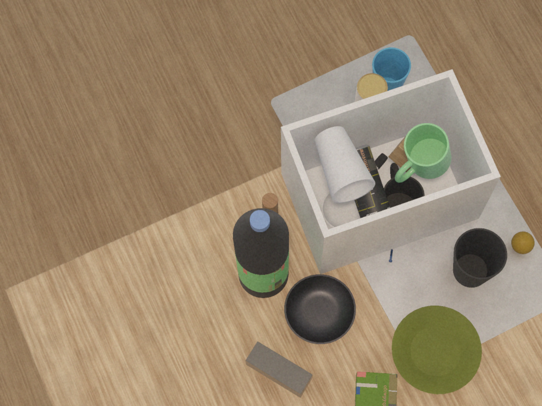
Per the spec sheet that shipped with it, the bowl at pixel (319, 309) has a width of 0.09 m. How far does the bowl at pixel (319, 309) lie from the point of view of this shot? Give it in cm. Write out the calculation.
True size ≈ 9.0 cm (your figure)
Endpoints: (284, 309), (355, 309)
Size in the image = 355 − 284 = 71 px
Focal length ≈ 1160 px
Distance from the camera = focal length × true size / size in the image = 1160 × 9.0 / 71 = 147.0 cm
